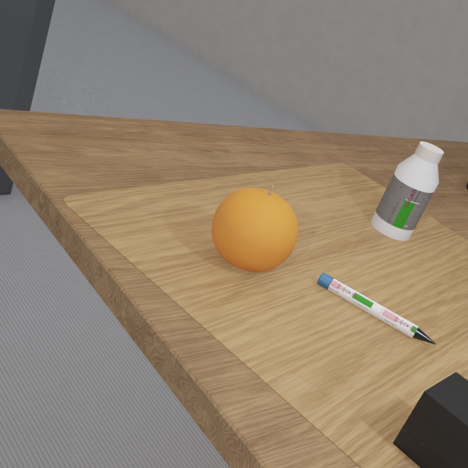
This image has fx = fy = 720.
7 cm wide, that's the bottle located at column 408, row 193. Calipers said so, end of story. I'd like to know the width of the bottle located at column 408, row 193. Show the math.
Actual size ≈ 7.0 cm (from the question)
Answer: 7.0 cm
